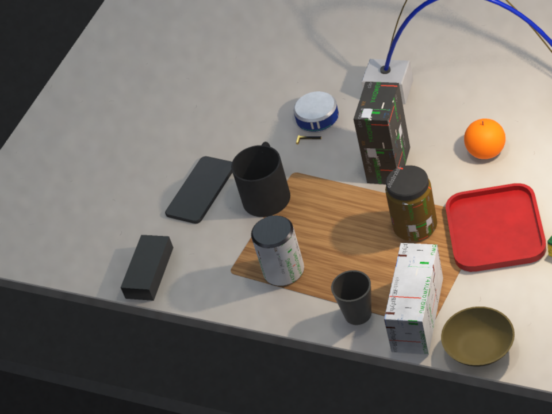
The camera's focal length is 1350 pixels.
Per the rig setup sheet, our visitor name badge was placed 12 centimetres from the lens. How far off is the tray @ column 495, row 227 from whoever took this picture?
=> 235 centimetres
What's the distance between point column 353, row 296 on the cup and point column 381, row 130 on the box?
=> 30 centimetres
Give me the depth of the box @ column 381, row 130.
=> 237 centimetres
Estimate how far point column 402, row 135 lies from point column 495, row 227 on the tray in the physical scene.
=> 25 centimetres
